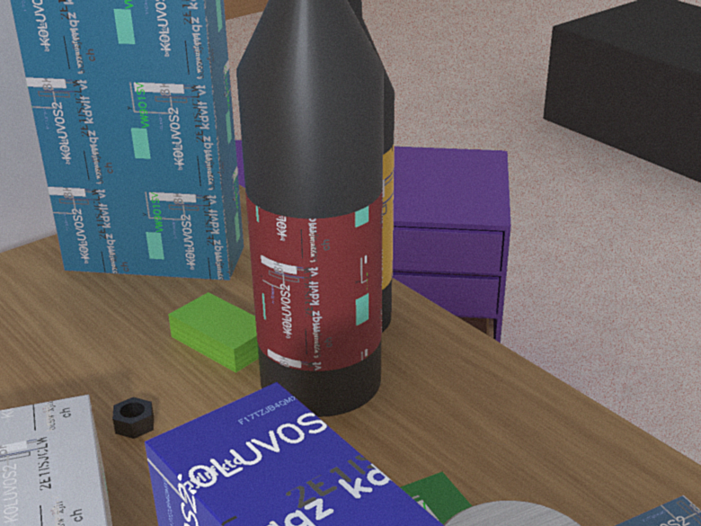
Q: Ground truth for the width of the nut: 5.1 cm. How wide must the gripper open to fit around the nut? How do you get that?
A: Physical size ≈ 5.1 cm (your figure)
So the width is 5.1 cm.
